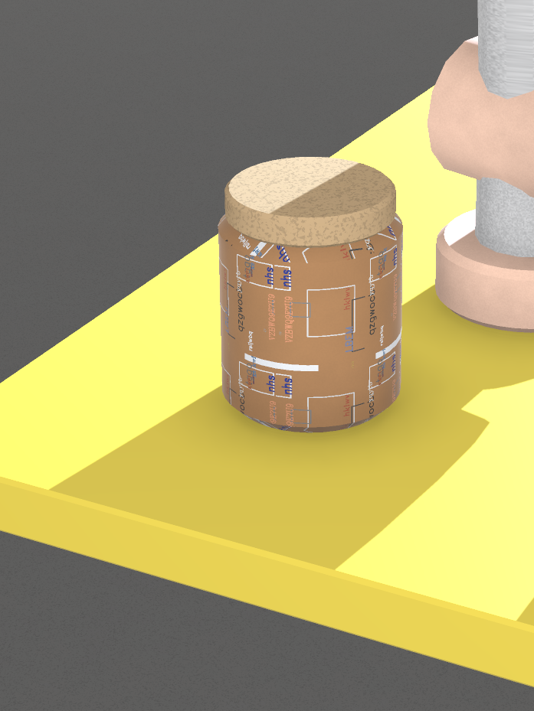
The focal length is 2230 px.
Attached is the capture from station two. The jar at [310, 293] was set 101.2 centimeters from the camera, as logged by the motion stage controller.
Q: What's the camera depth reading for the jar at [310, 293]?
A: 101.2 centimeters
